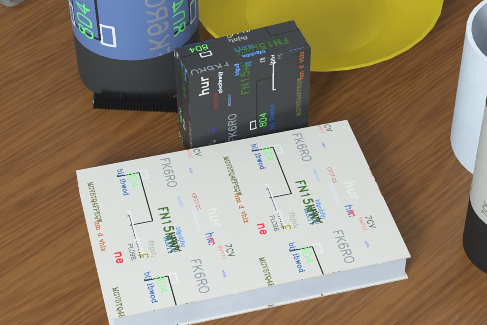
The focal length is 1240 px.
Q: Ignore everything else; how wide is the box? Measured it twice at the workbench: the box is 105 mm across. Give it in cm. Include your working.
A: Real size = 10.5 cm (as stated)
There's nothing to calculate: the width is 10.5 cm.
